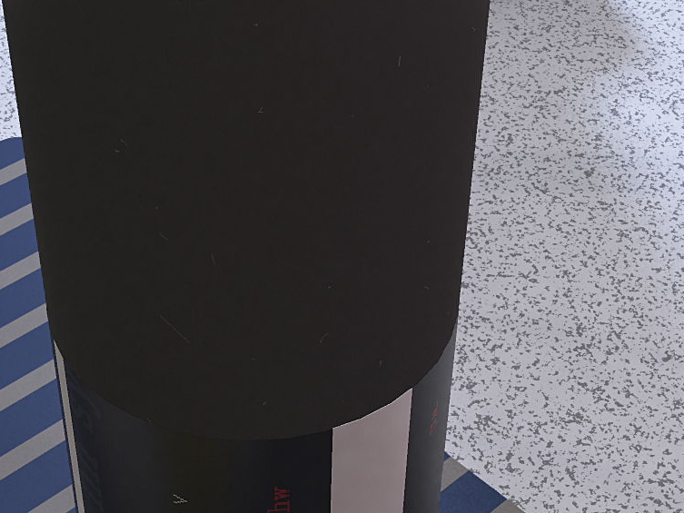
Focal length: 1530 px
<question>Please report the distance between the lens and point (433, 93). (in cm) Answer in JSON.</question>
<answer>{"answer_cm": 26.2}</answer>
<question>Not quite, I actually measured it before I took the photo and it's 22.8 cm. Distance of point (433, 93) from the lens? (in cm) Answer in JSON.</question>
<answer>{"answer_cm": 22.8}</answer>
